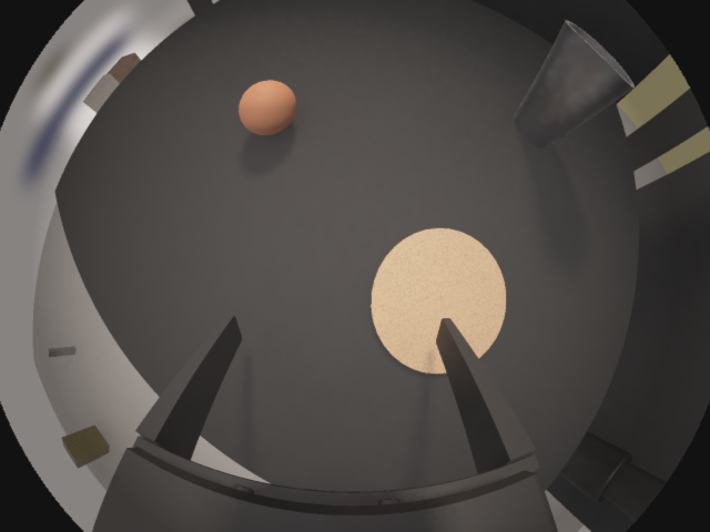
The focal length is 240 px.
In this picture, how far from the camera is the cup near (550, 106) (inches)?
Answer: 4.2
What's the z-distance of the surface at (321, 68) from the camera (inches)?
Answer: 6.6
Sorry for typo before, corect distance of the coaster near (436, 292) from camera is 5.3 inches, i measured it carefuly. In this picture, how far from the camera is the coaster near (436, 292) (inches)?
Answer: 5.3
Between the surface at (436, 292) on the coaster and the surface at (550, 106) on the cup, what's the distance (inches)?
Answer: 6.8
